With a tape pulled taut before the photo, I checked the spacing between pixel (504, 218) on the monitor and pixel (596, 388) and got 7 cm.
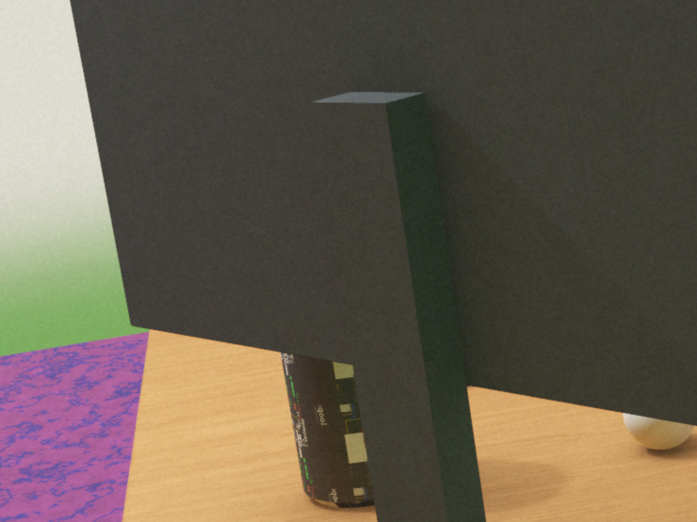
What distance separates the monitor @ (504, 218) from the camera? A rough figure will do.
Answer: about 66 cm
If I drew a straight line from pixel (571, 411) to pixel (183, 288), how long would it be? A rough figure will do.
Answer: about 26 cm
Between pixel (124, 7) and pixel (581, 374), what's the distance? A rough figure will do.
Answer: about 29 cm
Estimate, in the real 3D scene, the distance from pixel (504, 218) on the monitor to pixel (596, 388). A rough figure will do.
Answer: 7 cm
